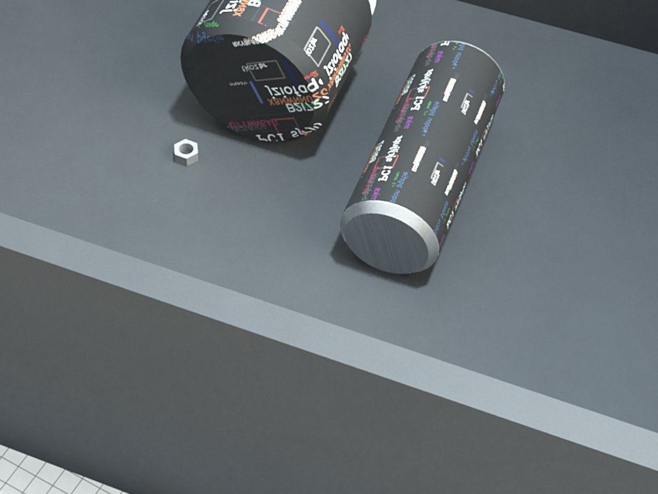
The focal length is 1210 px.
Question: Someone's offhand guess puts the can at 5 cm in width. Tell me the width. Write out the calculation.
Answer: Distance from the camera ≈ 63.5 cm
Edges: (379, 135), (469, 177)
Span in pixels = √((469 - 379)² + (177 - 135)²) = 99 px
Actual span = distance from the camera · span in pixels / focal length = 63.5 · 99 / 1210 = 5.2 cm
